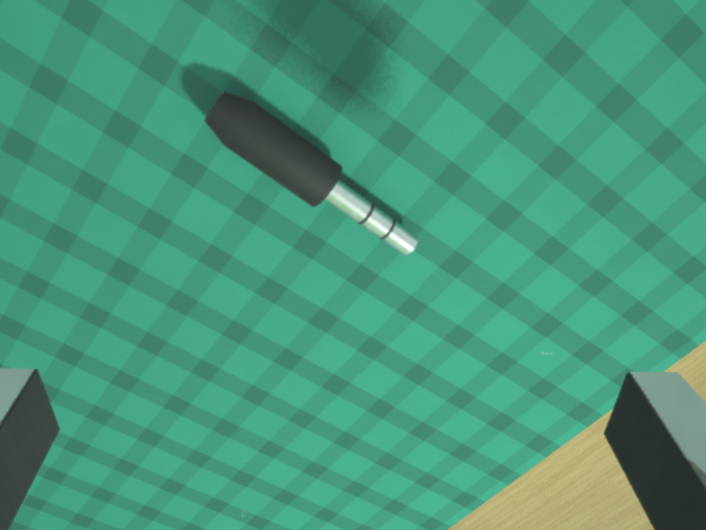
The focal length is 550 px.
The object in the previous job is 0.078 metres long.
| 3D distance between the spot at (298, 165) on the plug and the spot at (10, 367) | 0.121 metres. |
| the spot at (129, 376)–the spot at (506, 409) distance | 0.129 metres. |
